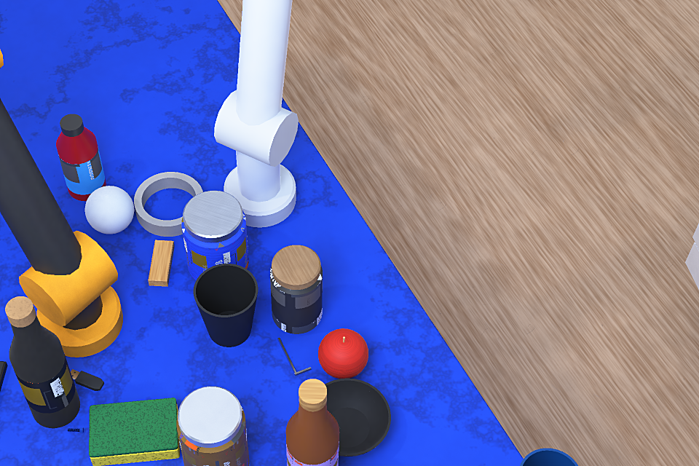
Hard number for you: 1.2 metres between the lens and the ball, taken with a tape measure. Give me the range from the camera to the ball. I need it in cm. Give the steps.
Depth = 120.0 cm (given)
So the depth is 120.0 cm.
